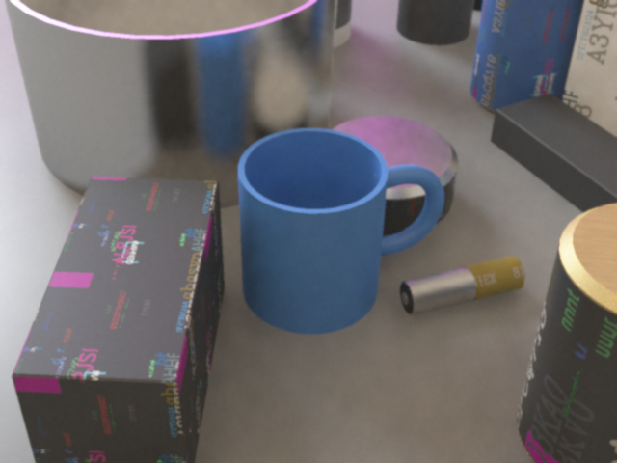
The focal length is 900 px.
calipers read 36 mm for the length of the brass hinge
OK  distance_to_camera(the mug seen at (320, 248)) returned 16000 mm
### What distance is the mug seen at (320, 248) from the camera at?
16000 mm can't be right. It looks like about 423 mm.

